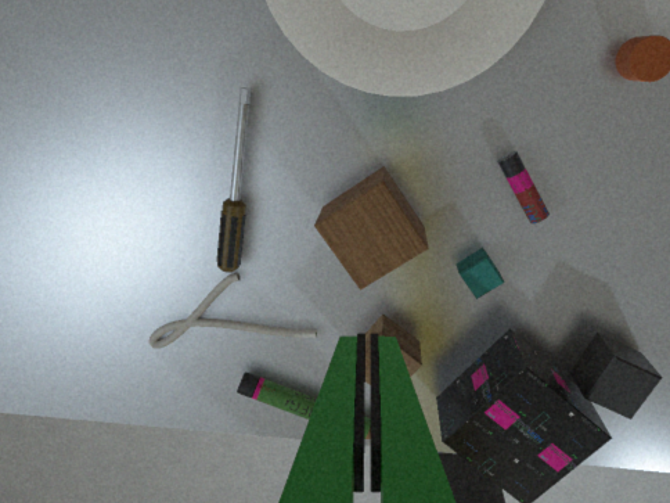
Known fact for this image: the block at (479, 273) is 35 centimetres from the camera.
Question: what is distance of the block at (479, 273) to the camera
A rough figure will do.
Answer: 35 centimetres

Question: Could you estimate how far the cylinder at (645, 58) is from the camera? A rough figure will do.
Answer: 30 centimetres

